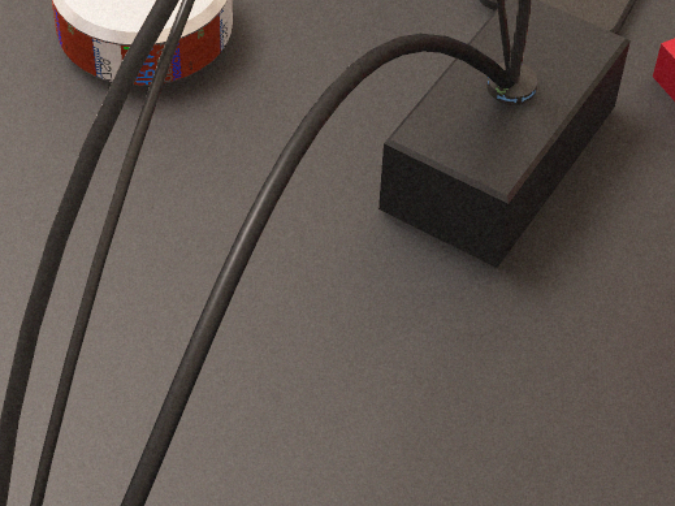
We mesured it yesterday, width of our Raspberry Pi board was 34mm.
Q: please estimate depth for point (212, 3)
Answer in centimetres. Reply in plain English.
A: I'd estimate 74.6 centimetres.
